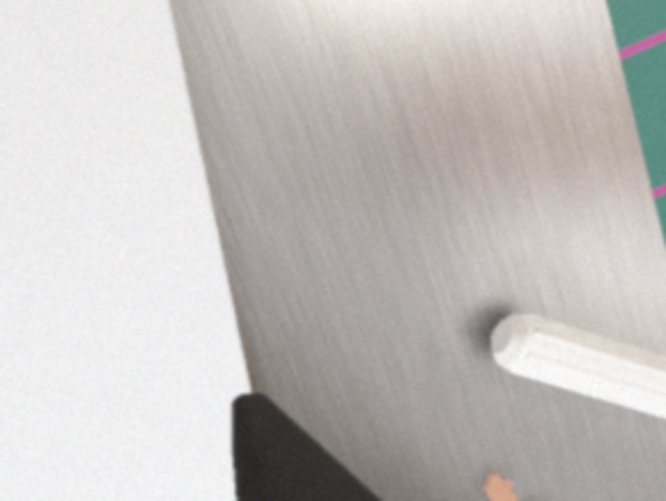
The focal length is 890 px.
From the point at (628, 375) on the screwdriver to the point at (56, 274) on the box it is 17 cm.
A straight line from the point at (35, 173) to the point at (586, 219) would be 16.5 cm long.
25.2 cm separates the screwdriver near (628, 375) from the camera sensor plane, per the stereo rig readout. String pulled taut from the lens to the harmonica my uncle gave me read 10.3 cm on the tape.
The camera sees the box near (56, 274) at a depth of 19.2 cm.
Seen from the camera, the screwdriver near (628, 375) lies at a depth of 25.2 cm.
